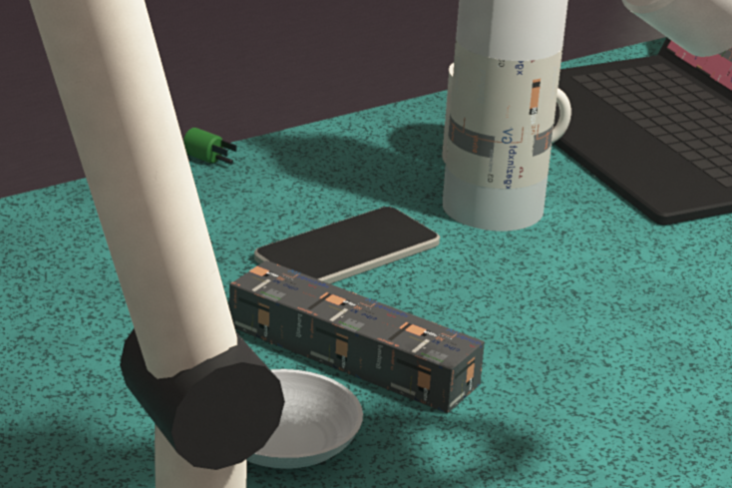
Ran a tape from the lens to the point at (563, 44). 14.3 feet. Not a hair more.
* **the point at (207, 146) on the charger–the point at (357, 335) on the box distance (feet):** 1.4
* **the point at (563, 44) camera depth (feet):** 14.3
